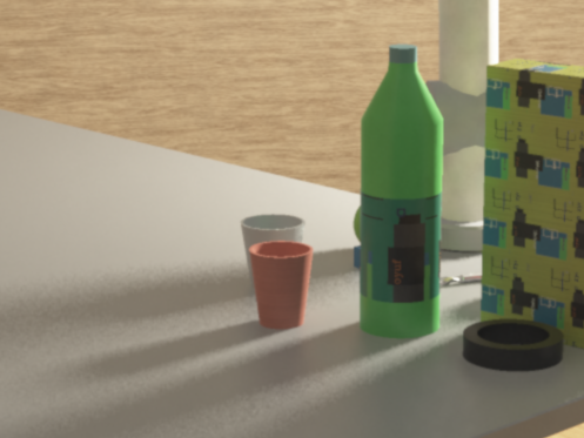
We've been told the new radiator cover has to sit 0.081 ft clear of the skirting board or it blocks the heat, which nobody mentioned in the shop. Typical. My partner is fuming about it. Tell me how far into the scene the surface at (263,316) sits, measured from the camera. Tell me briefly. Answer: I'd estimate 6.7 ft.
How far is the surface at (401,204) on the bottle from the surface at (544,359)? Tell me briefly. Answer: Roughly 0.7 ft.
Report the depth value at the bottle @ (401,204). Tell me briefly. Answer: 6.5 ft.
